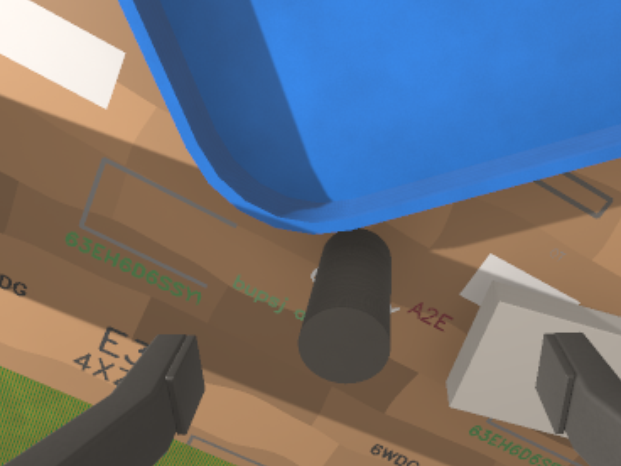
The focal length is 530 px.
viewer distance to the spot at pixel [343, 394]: 31.2 cm
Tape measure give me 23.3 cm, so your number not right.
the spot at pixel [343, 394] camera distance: 23.3 cm
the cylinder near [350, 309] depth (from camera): 14.8 cm
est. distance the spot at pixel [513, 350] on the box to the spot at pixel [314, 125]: 11.2 cm
